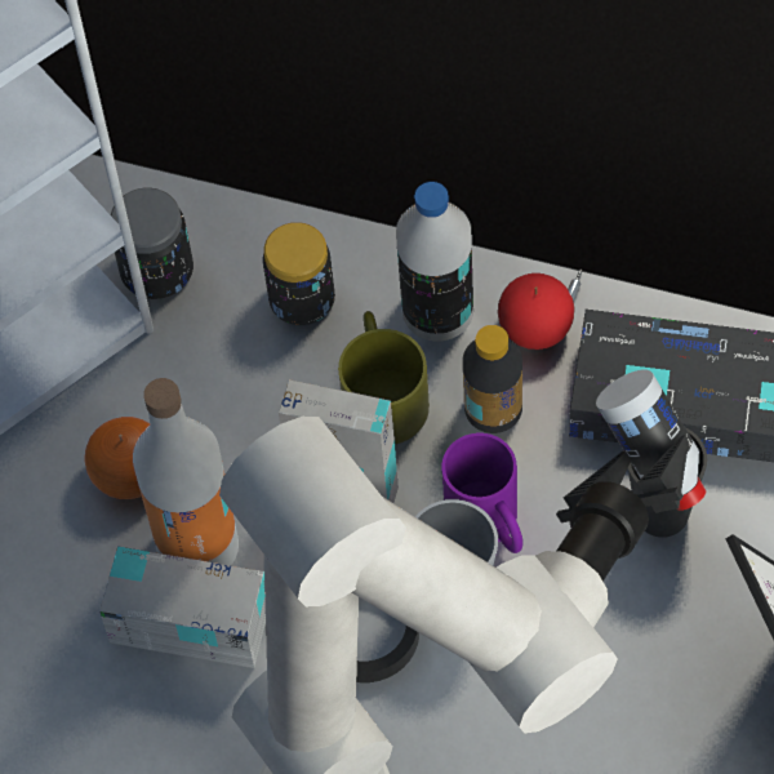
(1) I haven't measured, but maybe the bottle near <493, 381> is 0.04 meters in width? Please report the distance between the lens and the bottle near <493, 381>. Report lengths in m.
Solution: 2.66 meters.
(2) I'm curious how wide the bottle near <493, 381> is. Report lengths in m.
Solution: 0.05 meters.
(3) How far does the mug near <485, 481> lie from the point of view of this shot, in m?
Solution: 2.72 meters.
